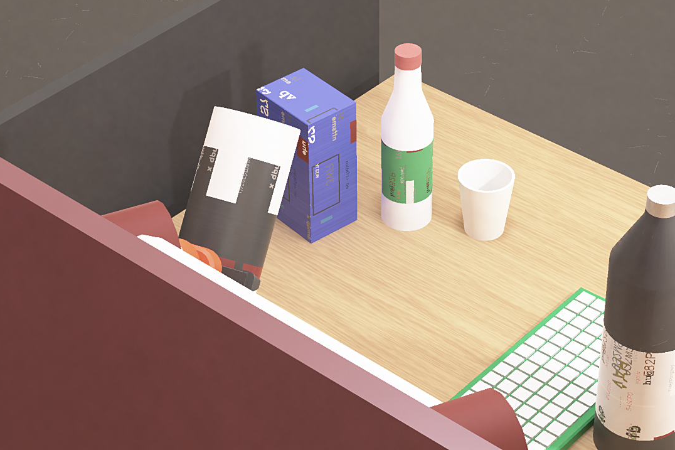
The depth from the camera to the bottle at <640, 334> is 1.8 metres.
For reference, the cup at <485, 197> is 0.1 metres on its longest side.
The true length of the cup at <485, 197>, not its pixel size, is 0.1 metres.
